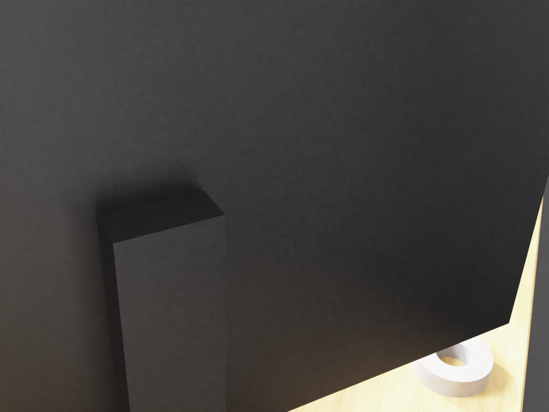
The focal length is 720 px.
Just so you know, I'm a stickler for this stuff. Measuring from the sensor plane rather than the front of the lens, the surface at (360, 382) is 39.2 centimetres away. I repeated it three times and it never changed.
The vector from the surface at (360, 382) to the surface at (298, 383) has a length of 4.3 centimetres.
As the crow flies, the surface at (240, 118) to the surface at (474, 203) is 15.1 centimetres.
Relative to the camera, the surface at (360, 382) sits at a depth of 39.2 centimetres.
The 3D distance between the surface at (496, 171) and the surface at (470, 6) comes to 9.5 centimetres.
